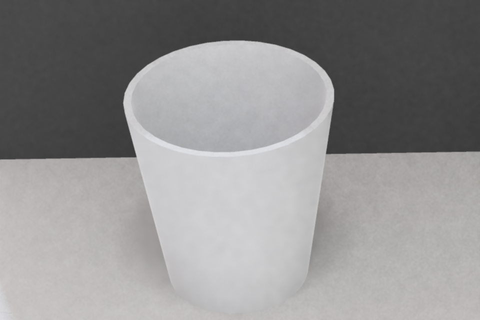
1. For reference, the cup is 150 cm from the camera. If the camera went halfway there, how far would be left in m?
0.75 meters
